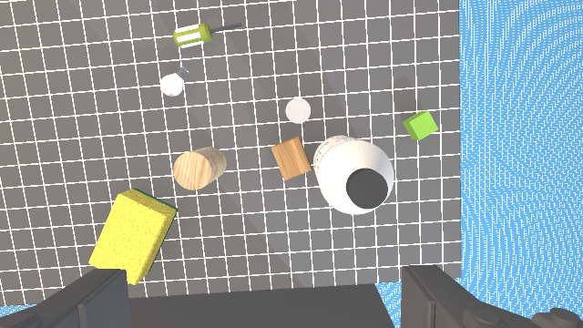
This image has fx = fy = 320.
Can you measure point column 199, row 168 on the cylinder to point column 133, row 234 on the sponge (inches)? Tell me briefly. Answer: About 5.1 in apart.
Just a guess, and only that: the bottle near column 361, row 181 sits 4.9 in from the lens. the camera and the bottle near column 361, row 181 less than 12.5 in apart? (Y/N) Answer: Y
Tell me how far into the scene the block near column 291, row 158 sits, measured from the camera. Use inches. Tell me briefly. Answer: The camera is 14.7 in from the block near column 291, row 158.
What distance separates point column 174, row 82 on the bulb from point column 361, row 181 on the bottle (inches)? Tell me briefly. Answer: Roughly 10.1 in in a straight line.
